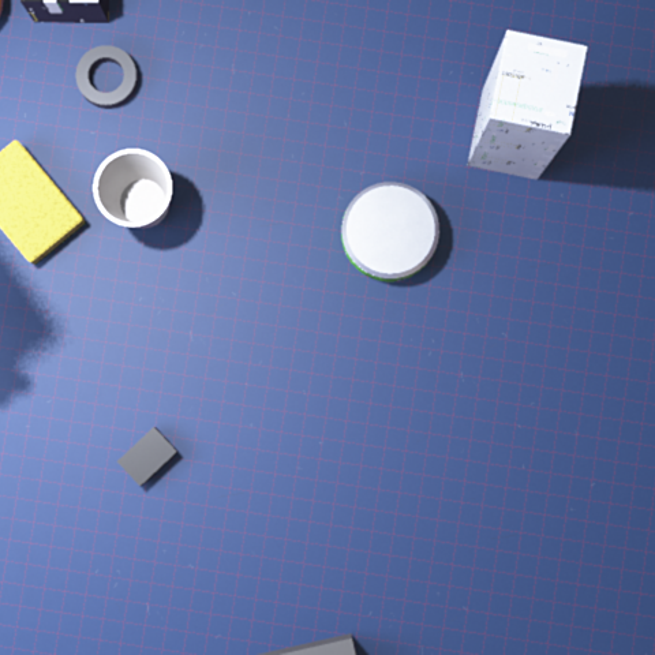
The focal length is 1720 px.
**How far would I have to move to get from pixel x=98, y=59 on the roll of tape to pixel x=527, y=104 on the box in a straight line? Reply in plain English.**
I'd say 0.42 m.

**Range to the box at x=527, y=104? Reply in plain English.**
About 1.33 m.

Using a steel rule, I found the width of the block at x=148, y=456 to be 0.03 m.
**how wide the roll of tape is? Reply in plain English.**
0.05 m wide.

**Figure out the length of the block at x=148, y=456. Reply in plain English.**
0.04 m end to end.

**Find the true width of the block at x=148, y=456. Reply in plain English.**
0.03 m

